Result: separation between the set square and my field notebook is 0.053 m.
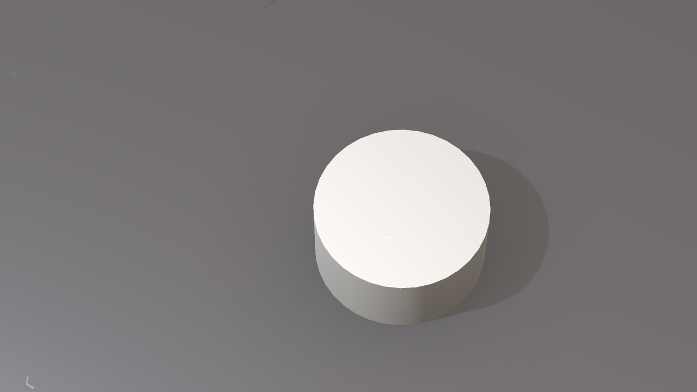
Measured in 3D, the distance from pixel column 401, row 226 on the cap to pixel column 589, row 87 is 0.093 m.
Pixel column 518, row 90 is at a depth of 0.62 m.
